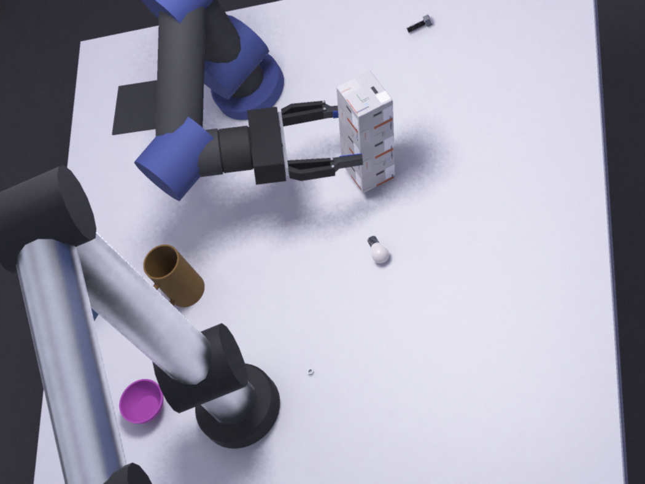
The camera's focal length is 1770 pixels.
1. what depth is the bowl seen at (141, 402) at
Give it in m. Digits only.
3
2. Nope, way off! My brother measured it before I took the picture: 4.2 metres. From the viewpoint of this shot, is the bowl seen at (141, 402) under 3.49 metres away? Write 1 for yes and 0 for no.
0
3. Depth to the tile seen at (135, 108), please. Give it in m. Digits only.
4.63
